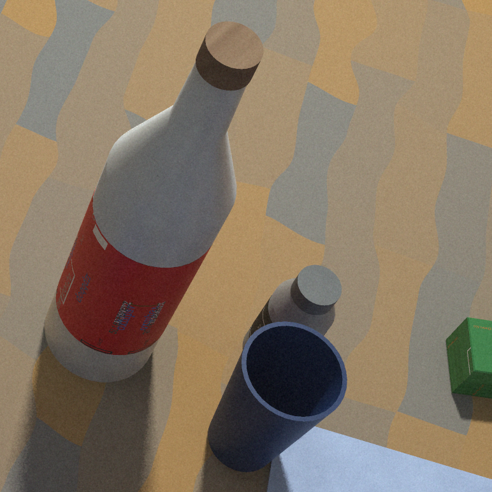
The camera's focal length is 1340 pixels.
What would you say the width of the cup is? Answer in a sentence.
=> The cup measures 62 mm across.
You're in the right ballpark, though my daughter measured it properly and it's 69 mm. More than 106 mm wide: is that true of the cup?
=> No
